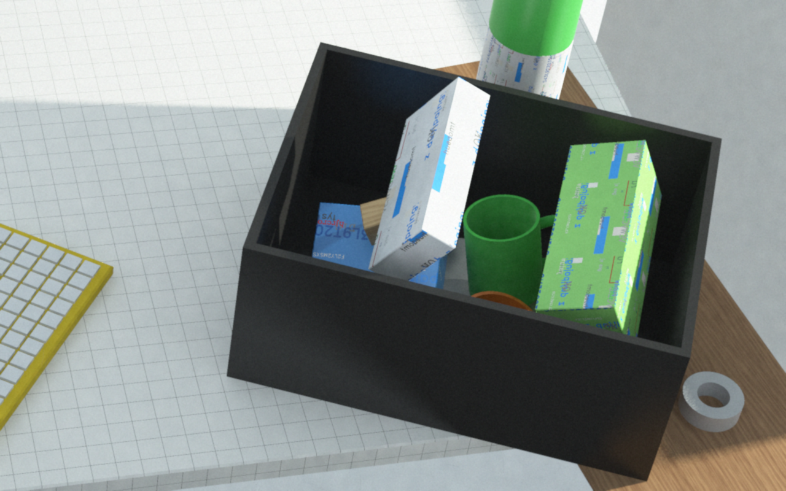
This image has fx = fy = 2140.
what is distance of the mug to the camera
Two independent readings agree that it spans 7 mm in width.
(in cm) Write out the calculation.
7 mm can't be right, so I'll go by the picture.
Real span ≈ 7.4 cm
Endpoints: (465, 240), (541, 254)
Span in pixels = √((541 - 465)² + (254 - 240)²) = 77 px
Distance = focal length × real span / span in pixels = 2140 × 7.4 / 77 = 205.7 cm
